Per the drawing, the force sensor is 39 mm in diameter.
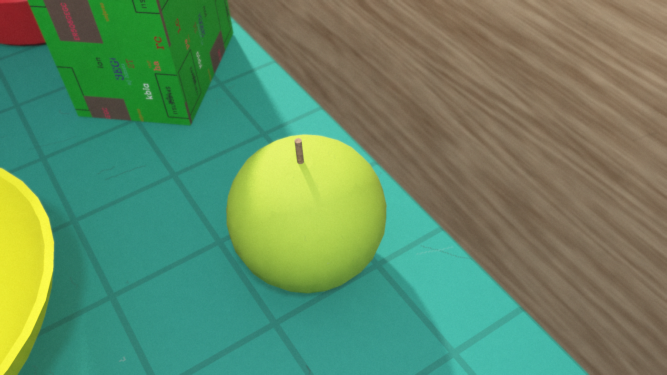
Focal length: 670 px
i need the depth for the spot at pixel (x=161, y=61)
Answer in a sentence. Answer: The depth at the spot at pixel (x=161, y=61) is 304 mm.
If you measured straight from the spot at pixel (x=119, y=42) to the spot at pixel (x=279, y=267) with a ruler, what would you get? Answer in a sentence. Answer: Between the spot at pixel (x=119, y=42) and the spot at pixel (x=279, y=267), the distance is 139 mm.
